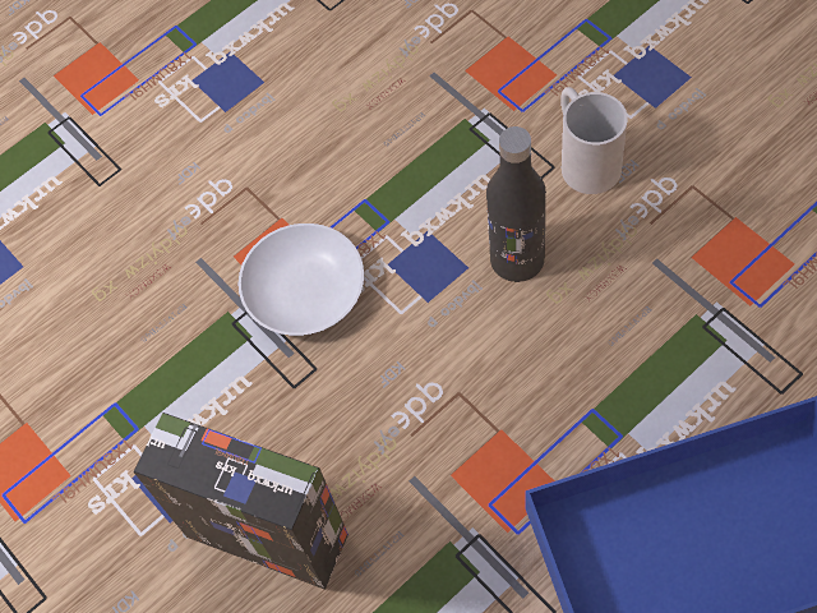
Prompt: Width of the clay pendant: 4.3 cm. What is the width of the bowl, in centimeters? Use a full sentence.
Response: For the bowl, the width is 13.6 cm.

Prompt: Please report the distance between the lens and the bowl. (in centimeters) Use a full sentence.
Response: The distance from the camera to the bowl is 143 cm.

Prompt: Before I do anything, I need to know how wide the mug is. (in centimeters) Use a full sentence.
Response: The width across the mug works out to 6.6 cm.

